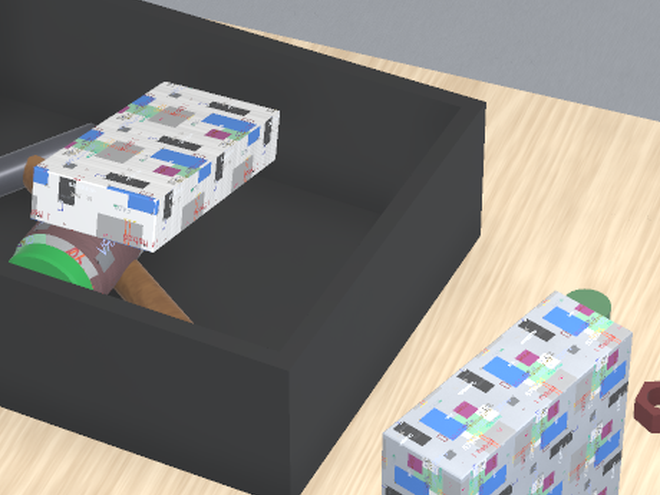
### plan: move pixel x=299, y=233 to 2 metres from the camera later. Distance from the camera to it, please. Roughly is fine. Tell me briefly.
2.1 metres, roughly.

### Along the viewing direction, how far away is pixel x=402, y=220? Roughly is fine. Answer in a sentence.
I'd estimate 1.9 metres.

